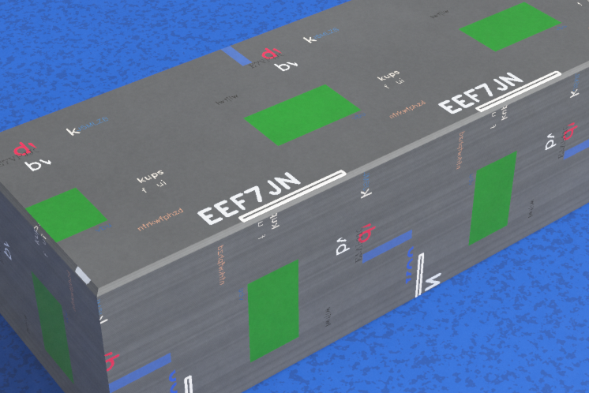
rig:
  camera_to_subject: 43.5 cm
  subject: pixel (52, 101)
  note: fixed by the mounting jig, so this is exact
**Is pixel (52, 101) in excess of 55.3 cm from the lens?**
No

